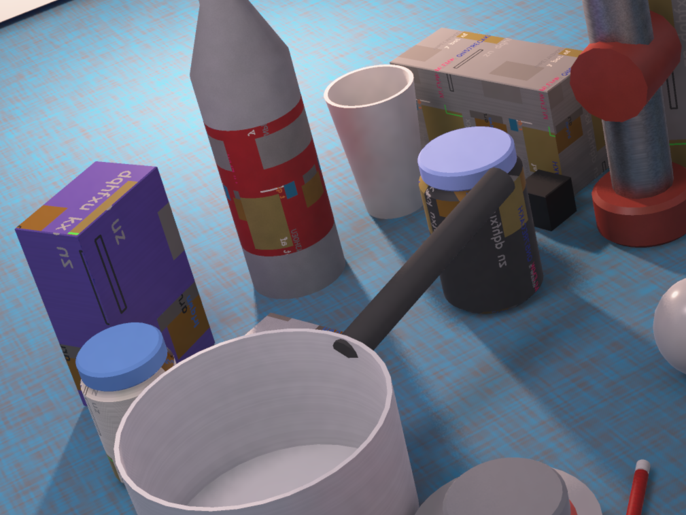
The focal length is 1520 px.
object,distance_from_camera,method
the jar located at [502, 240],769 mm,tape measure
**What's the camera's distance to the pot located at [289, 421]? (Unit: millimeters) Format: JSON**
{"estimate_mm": 725}

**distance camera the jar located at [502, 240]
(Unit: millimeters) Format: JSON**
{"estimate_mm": 769}

